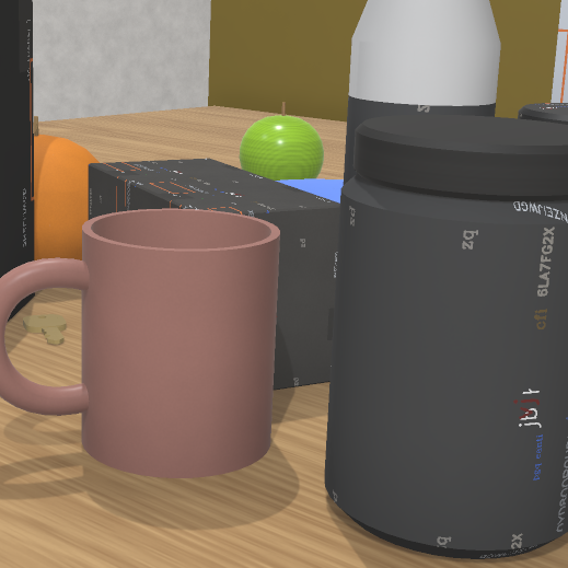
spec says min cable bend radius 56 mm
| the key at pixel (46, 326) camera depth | 509 mm |
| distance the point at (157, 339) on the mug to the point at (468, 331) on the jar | 104 mm |
